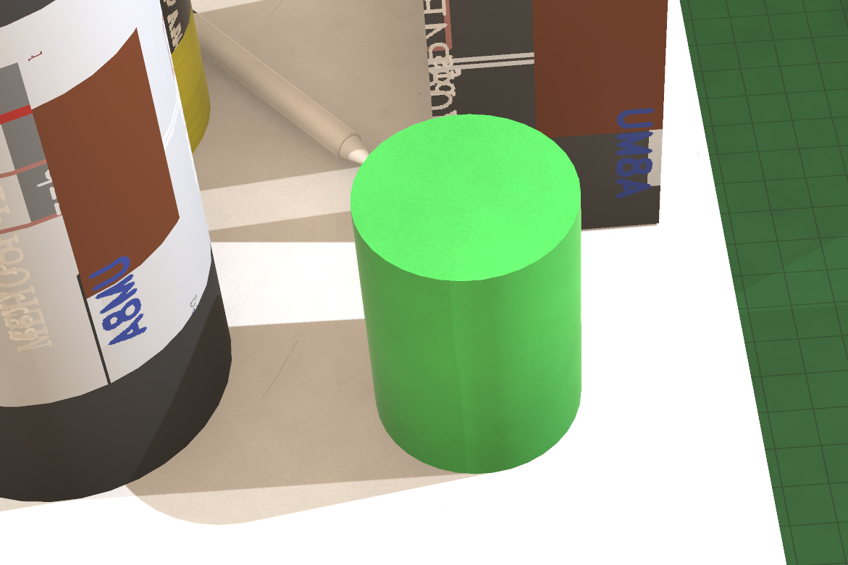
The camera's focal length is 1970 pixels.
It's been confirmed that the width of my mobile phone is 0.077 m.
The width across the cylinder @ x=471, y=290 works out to 0.053 m.
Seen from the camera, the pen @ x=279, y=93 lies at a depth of 0.593 m.
